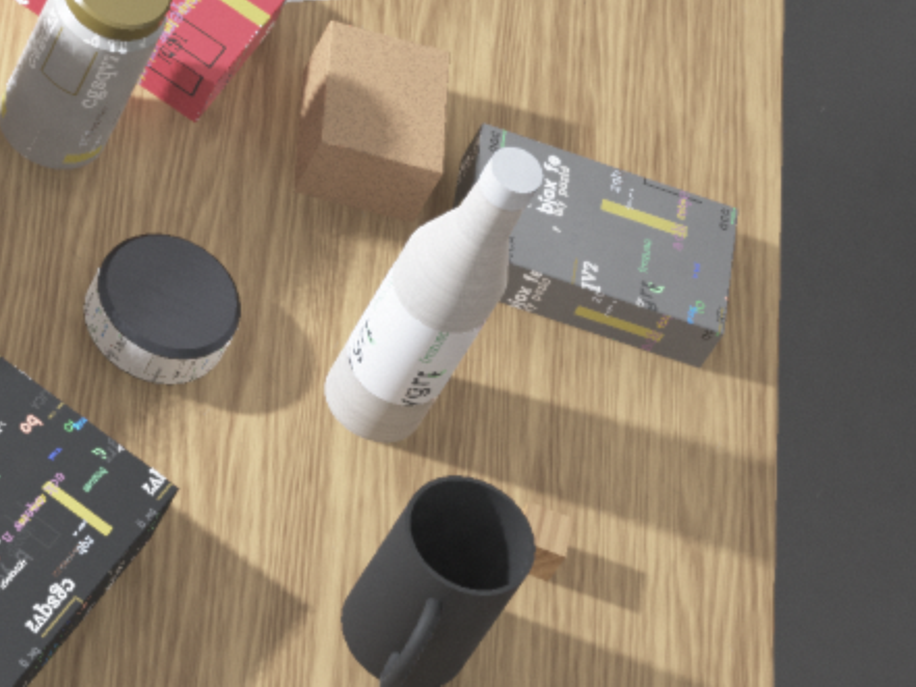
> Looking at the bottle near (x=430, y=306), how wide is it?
6 cm
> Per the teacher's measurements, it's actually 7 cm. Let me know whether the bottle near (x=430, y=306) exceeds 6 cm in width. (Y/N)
Y
